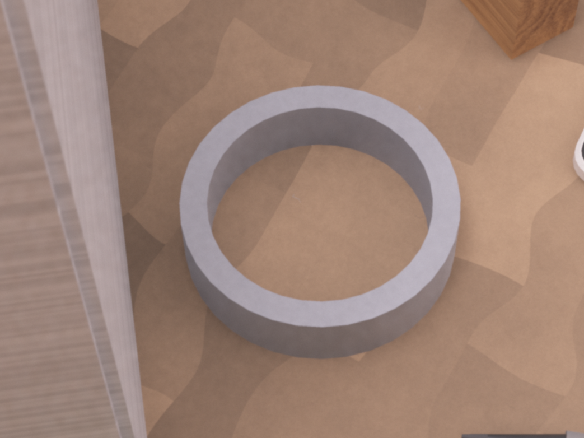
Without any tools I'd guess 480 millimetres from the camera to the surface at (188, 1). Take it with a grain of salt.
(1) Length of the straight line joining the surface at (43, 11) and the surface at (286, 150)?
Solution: 265 millimetres
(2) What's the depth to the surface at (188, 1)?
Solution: 622 millimetres
